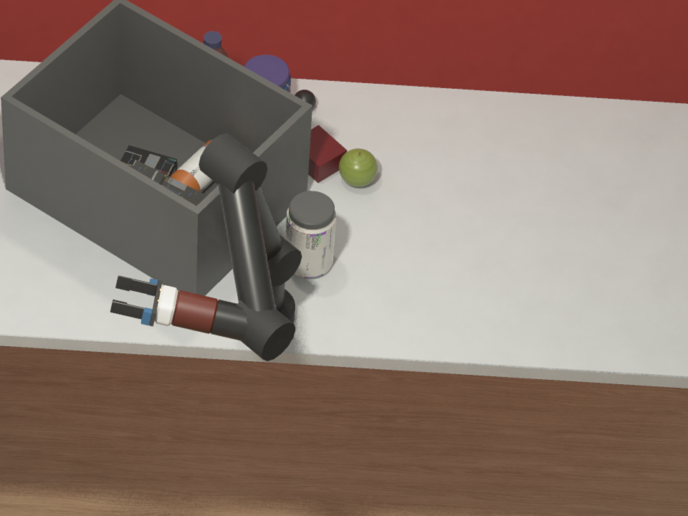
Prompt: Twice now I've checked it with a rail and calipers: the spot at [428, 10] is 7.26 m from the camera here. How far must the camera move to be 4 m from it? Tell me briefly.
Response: It works out to 3.26 m.

